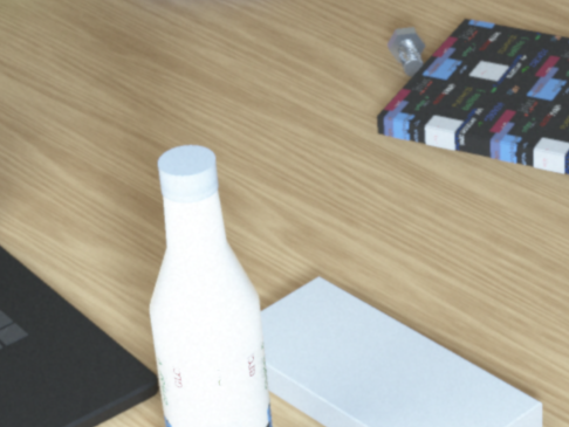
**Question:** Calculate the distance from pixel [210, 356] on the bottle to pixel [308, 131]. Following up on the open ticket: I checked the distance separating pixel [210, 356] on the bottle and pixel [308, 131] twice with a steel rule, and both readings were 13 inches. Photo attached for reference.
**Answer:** 13 inches

